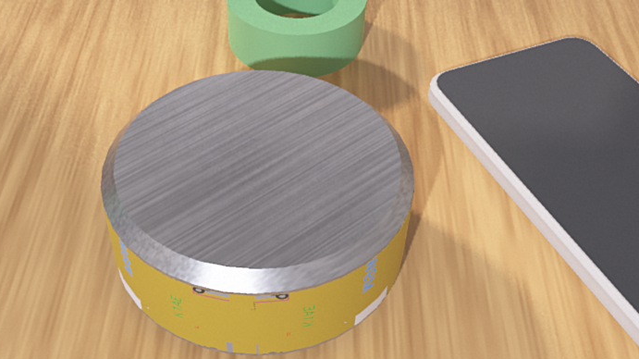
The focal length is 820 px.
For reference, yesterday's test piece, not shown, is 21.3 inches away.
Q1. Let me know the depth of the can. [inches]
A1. About 8.2 inches.

